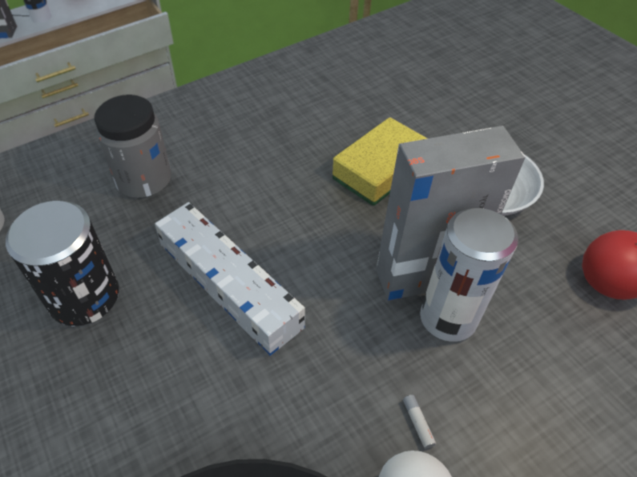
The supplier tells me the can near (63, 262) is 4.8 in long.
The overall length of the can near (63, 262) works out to 4.8 in.
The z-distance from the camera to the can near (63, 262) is 18.5 in.
